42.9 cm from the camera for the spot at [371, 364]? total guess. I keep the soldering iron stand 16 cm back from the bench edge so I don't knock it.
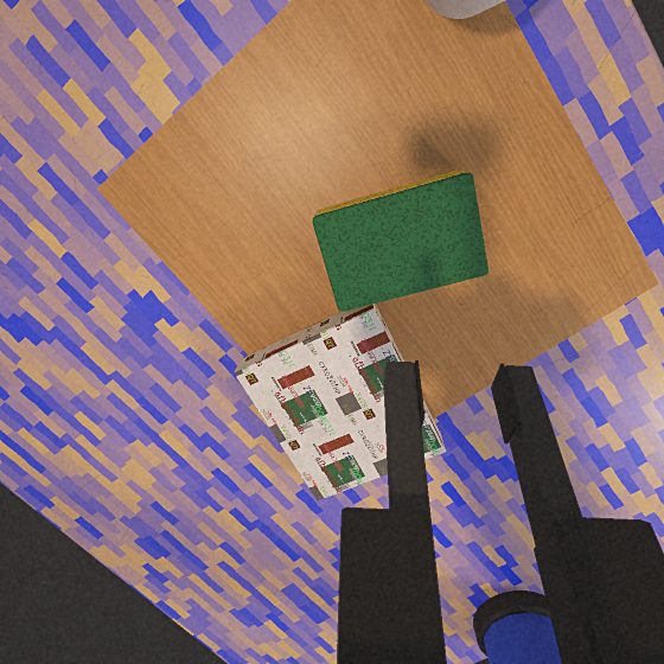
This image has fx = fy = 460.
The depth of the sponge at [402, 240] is 31 cm.
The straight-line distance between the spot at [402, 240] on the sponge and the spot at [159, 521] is 36.3 cm.
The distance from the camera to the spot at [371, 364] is 35.4 cm.
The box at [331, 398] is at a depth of 36.7 cm.
